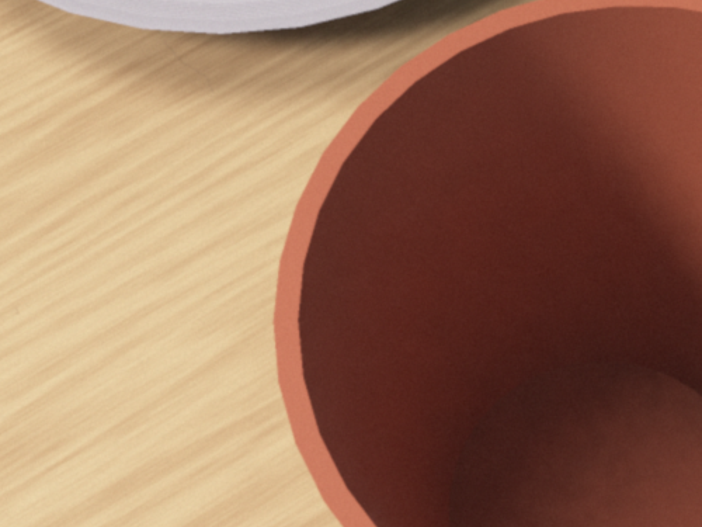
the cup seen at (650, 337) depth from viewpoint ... 26.4 centimeters
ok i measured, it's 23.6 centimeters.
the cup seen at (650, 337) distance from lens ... 23.6 centimeters
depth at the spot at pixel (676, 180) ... 19.8 centimeters
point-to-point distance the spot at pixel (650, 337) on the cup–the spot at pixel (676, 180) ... 4.5 centimeters
